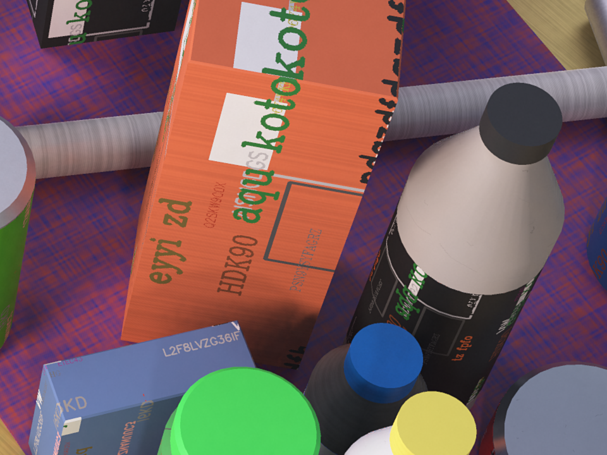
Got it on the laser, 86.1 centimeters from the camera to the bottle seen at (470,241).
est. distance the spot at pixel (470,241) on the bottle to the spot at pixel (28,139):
21.1 centimeters
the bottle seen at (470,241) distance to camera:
86.1 centimeters
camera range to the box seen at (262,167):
85.9 centimeters
